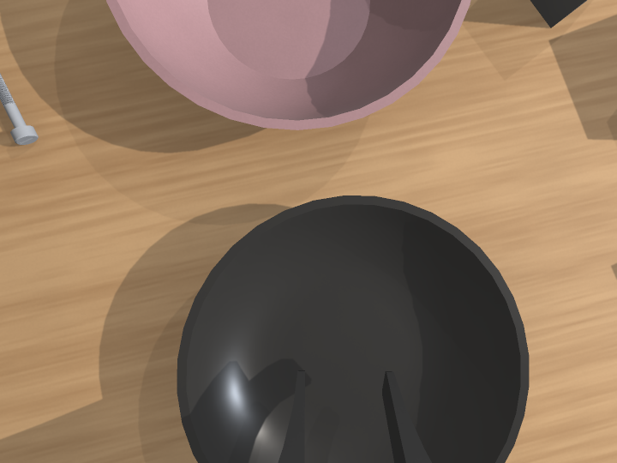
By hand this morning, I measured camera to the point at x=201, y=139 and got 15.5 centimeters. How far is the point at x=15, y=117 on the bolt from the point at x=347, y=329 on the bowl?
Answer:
It comes to 14.5 centimeters.
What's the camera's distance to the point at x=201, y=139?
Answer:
The answer is 15.5 centimeters.
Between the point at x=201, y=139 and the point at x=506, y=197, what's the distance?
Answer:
It comes to 12.4 centimeters.
